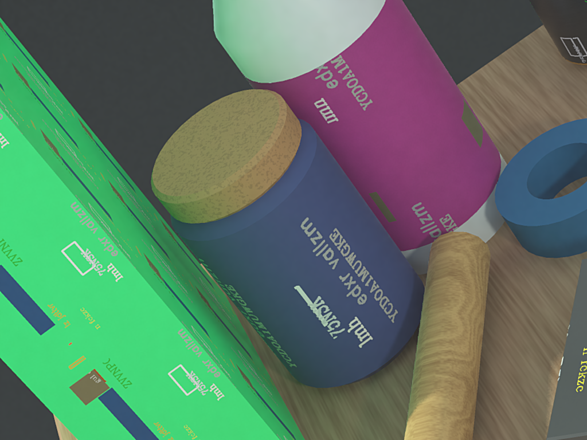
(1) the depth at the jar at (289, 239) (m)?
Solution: The depth is 0.652 meters.
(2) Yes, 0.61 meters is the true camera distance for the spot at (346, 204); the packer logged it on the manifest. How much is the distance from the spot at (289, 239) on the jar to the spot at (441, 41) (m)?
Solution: It comes to 1.327 meters.
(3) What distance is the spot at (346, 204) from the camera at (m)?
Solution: It's 0.61 meters.
